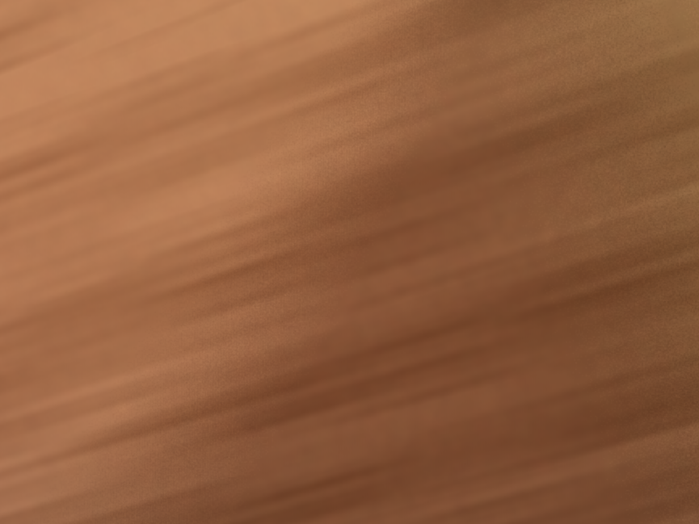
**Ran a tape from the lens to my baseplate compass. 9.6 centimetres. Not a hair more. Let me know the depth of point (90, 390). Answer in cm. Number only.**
24.4

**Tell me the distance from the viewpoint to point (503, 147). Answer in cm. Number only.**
21.9

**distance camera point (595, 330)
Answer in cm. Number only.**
22.4

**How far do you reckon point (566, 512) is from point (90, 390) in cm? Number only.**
8.7

